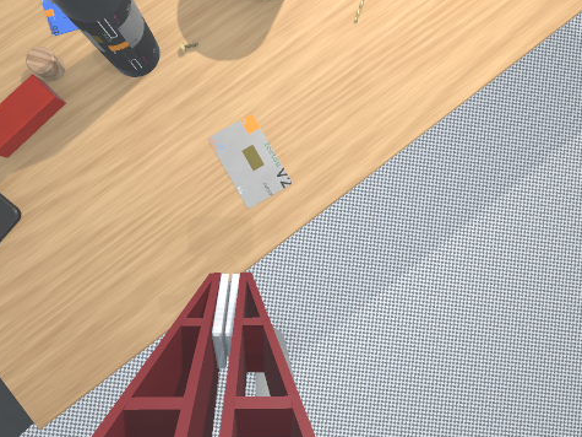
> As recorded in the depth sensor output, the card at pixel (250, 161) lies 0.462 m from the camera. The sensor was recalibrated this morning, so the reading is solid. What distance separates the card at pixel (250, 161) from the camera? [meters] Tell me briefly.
In camera coordinates, the card at pixel (250, 161) has a depth of 0.462 m.
